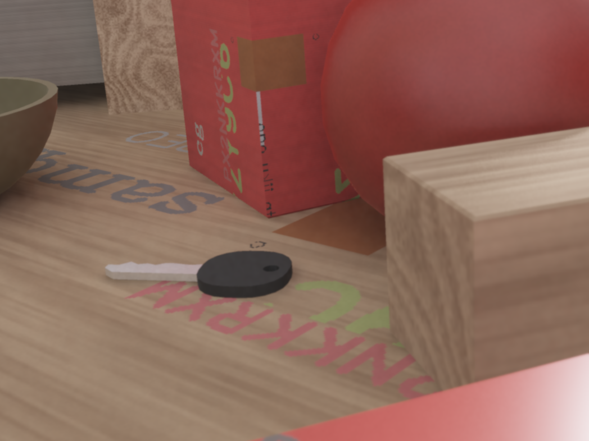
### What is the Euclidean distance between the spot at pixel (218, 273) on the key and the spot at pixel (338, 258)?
Approx. 0.032 m

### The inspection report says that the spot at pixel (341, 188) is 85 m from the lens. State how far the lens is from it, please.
About 0.28 m, going by the photo. Is 85 m a typo?

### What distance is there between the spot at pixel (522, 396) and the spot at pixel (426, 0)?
Approx. 0.115 m

